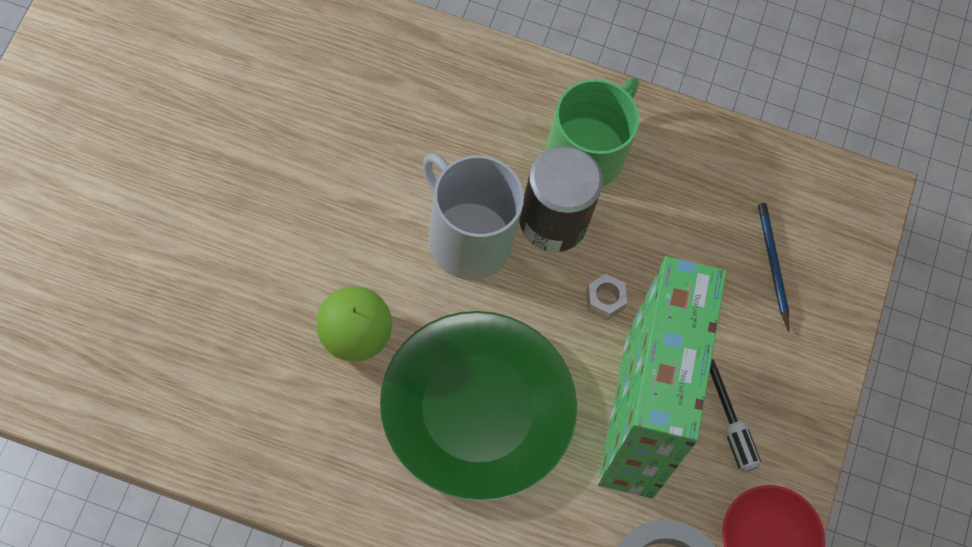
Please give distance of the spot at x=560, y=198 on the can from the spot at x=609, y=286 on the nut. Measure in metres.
about 0.13 metres
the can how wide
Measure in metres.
about 0.07 metres
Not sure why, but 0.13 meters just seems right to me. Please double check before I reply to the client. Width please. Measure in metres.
about 0.07 metres
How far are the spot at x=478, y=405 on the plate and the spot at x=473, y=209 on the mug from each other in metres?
about 0.22 metres
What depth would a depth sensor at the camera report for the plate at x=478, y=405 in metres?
about 1.54 metres
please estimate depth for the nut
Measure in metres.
about 1.59 metres
